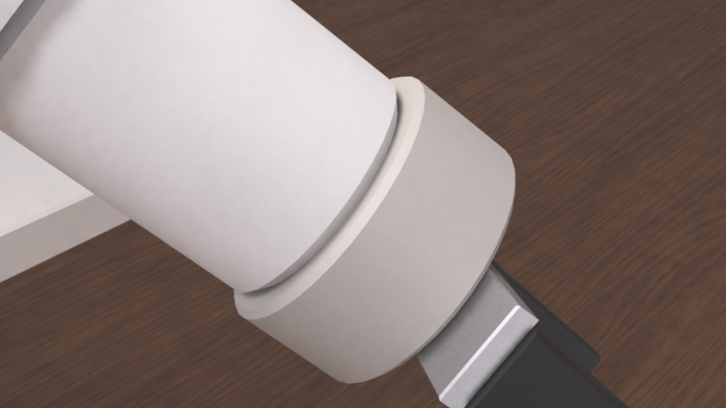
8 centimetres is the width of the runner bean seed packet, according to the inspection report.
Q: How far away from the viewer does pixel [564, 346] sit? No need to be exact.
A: It's 31 centimetres away.
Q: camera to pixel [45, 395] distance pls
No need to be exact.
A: Around 160 centimetres.
